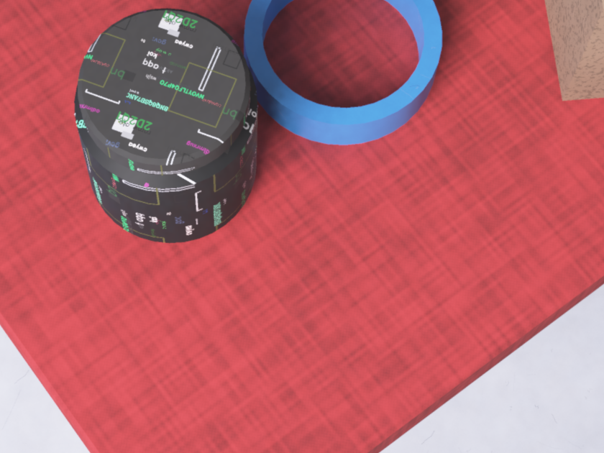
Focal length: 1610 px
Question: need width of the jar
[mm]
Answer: 76 millimetres

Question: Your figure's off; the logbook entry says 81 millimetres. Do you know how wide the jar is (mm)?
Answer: 81 millimetres

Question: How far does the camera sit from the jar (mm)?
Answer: 704 millimetres

